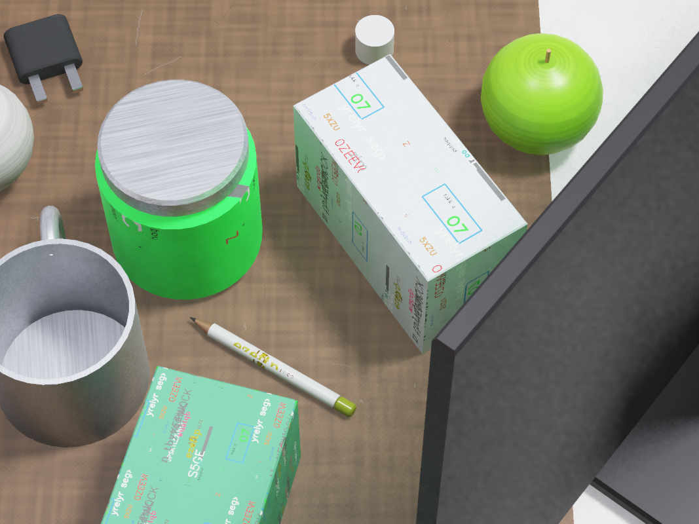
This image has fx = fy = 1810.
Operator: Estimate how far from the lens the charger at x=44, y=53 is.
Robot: Approximately 107.4 cm.
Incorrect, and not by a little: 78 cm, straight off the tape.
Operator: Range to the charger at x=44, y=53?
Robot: 78 cm.
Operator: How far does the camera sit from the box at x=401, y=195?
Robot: Approximately 68.5 cm.
